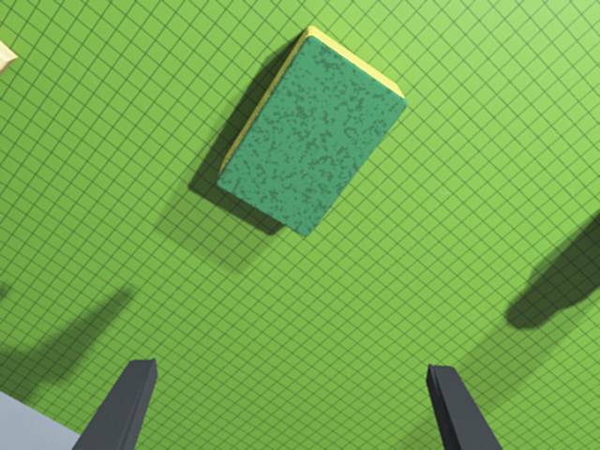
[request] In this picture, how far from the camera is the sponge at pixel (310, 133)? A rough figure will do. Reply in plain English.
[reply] Roughly 29 cm.
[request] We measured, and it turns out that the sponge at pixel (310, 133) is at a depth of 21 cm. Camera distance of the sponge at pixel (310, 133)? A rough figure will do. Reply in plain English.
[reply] According to the information above, 21 cm.
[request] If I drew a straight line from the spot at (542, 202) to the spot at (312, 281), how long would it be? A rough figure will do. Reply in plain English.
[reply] I get 11 cm.
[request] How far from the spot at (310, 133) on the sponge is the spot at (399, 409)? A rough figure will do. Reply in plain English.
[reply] 18 cm
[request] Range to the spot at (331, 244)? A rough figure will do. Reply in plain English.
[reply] The camera is 26 cm from the spot at (331, 244).
